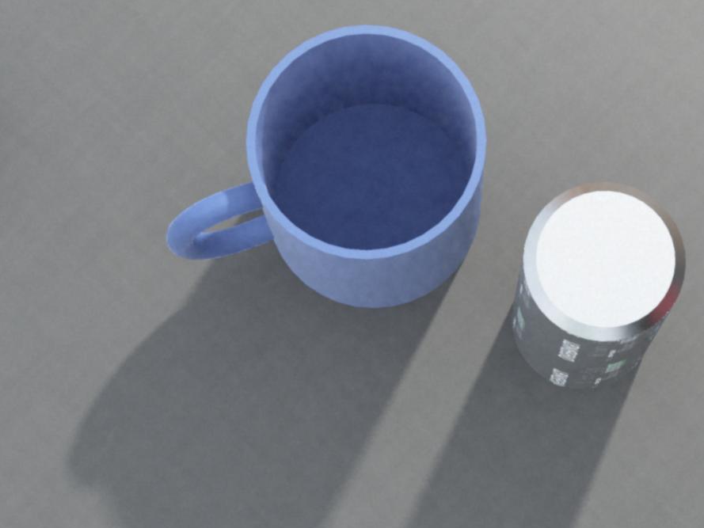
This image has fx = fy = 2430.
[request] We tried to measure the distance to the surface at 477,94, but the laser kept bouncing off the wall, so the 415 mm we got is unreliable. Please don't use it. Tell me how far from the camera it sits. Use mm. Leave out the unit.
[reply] 940
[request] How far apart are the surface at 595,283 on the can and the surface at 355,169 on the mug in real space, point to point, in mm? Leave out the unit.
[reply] 168
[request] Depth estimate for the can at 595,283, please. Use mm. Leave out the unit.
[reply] 790
